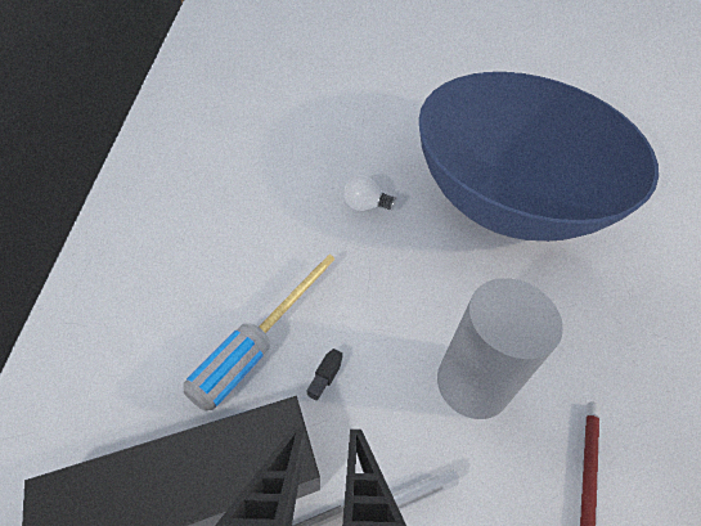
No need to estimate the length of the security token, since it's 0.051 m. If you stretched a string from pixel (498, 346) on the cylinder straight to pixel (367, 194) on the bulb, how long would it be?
0.176 m
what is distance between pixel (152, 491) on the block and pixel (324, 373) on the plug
0.103 m
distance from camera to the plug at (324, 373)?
0.276 m
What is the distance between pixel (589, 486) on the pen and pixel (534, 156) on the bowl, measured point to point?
0.278 m
